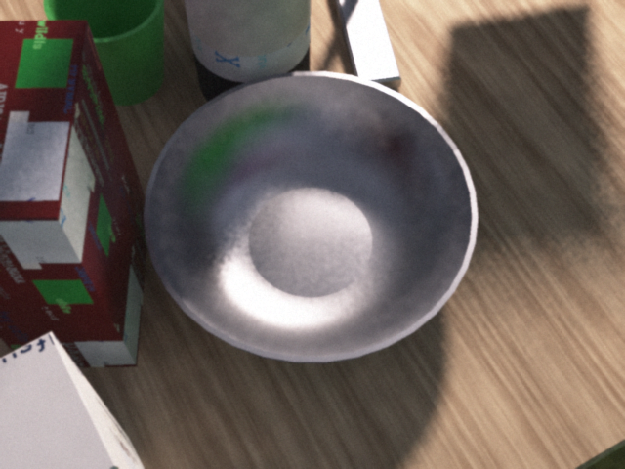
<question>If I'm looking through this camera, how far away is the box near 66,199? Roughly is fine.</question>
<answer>33 centimetres</answer>
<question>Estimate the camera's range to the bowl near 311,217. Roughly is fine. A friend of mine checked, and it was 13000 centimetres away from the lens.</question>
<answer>I think there's been a mix-up: it looks like 52 centimetres, not 13000 centimetres.</answer>
